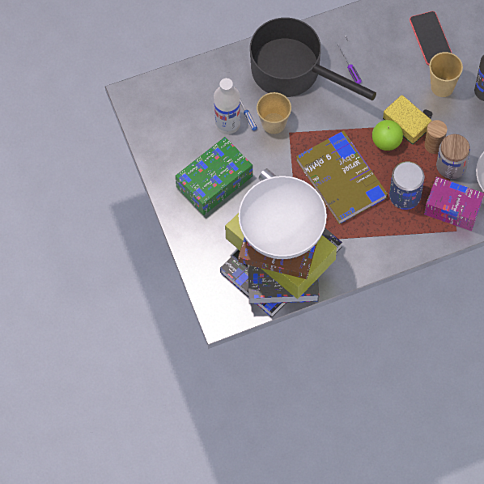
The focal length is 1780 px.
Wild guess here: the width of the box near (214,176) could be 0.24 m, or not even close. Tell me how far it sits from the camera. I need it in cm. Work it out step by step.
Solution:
Physical size ≈ 11.1 cm
Opposite edges: (199, 157), (229, 194)
Size in the image = √((229 - 199)² + (194 - 157)²) = 48 px
Distance from the camera = focal length × physical size / size in the image = 1780 × 11.1 / 48 = 411.6 cm
